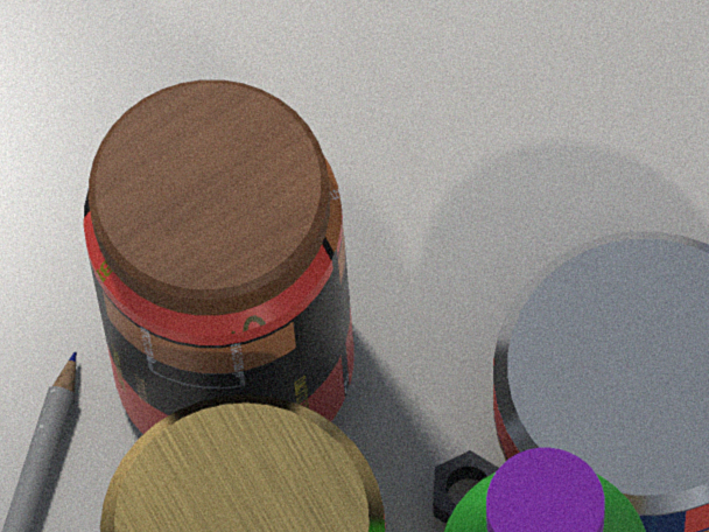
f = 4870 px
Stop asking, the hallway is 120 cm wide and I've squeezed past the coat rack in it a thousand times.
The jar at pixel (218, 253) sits 127 cm from the camera.
